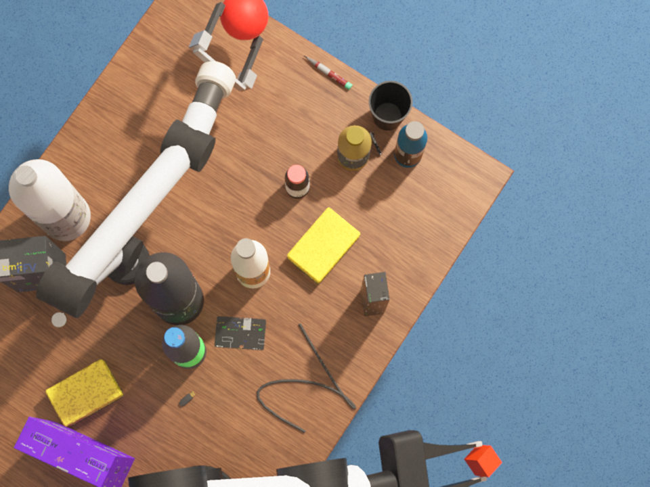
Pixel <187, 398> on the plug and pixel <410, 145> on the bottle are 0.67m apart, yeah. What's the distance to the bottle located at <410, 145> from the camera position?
around 2.45m
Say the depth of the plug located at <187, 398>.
around 2.5m
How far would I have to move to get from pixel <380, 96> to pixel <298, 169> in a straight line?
around 0.25m
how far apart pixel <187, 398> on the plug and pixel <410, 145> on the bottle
0.67m
